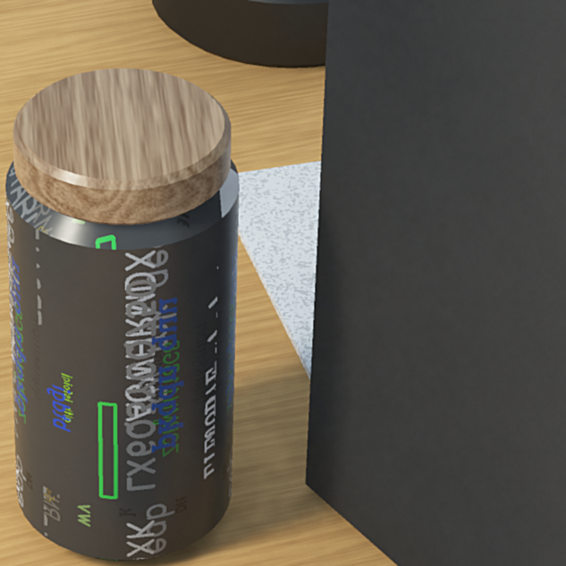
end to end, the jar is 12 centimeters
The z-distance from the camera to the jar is 61.1 centimeters.
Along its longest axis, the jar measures 12 centimeters.
